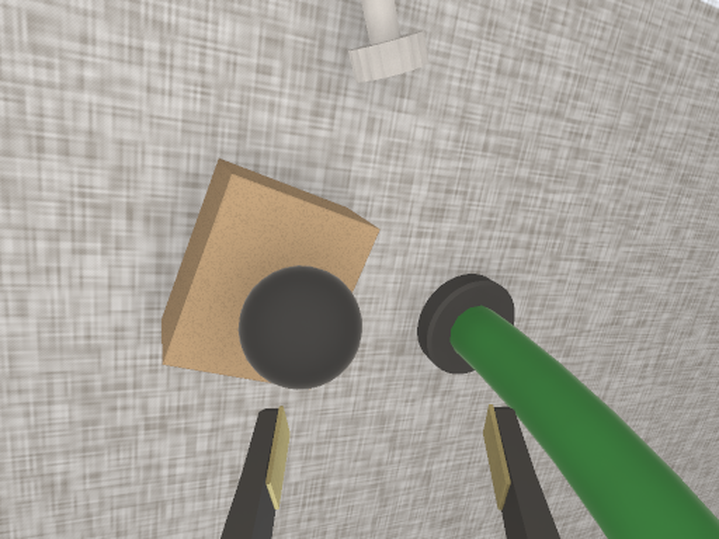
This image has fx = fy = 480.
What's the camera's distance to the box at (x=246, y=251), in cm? 27 cm.
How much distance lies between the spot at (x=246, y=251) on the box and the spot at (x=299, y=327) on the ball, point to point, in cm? 6.7 cm.
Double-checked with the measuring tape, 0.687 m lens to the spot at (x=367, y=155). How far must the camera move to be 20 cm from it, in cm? 48.7 cm.
